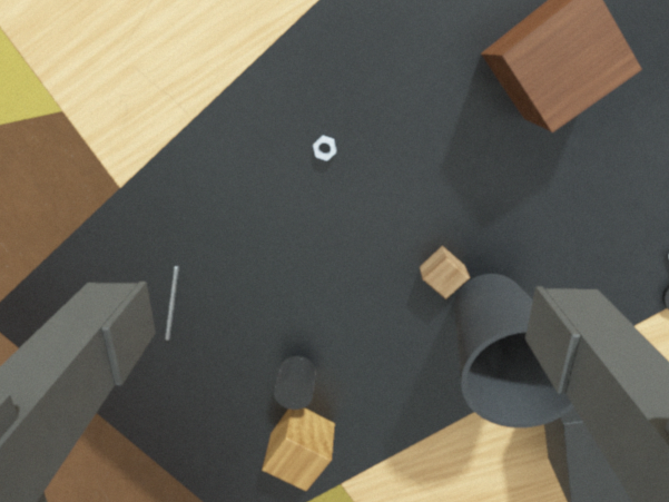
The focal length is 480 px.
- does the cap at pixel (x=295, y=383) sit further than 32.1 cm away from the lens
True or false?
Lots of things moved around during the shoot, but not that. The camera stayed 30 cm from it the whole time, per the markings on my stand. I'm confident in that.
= false
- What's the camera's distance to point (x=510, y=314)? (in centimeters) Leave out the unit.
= 23.3
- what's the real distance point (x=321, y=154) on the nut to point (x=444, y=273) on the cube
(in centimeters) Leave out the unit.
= 9.6
